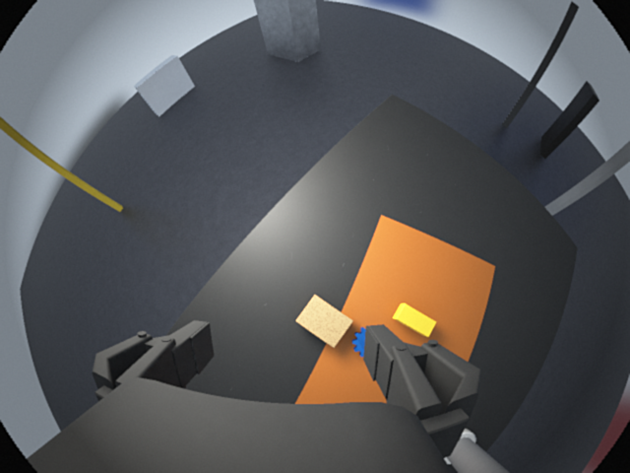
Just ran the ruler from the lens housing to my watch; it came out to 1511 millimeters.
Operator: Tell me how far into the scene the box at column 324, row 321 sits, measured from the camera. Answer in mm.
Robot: The box at column 324, row 321 sits about 373 millimeters away.
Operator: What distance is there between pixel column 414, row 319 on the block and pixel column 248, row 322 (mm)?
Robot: Roughly 311 millimeters in a straight line.
